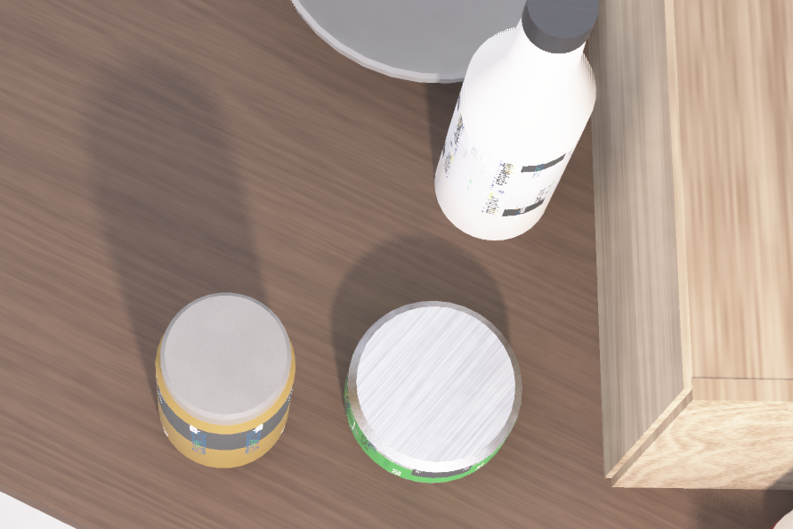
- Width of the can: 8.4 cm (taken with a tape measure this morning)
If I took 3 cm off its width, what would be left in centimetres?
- That would be 5.4 cm.
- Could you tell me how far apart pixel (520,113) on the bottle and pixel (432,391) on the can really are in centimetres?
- I get 15.9 cm.
